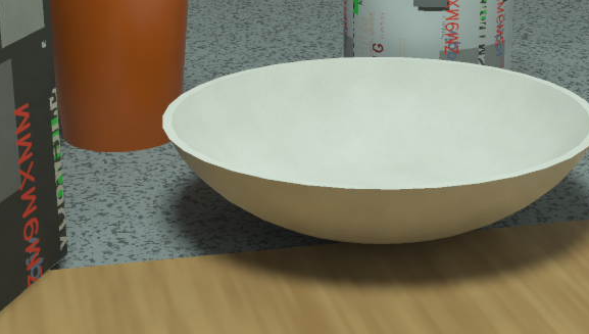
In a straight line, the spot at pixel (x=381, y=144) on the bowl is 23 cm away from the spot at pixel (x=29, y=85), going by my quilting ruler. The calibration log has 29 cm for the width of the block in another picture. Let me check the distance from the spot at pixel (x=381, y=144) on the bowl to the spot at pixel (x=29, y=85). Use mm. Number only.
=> 230
